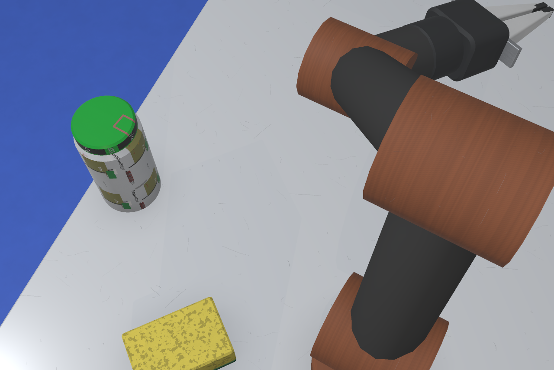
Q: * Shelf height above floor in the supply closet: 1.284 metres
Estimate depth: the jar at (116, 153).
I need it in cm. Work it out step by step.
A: True size ≈ 6.4 cm
Endpoints: (87, 169), (146, 138)
Size in the image = √((146 - 87)² + (169 - 138)²) = 67 px
Focal length ≈ 660 px
Distance = focal length · true size / size in the image = 660 · 6.4 / 67 = 63.0 cm
